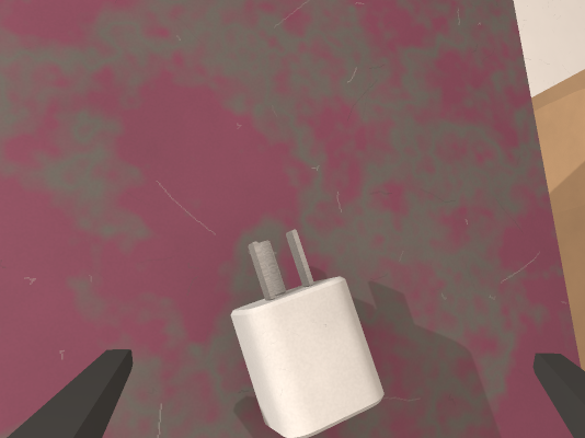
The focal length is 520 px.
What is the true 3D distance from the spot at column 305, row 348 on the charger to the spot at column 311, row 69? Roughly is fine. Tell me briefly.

Looks like 11 cm.

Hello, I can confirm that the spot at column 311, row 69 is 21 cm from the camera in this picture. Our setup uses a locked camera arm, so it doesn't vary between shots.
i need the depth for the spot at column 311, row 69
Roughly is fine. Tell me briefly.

It's 21 cm away.

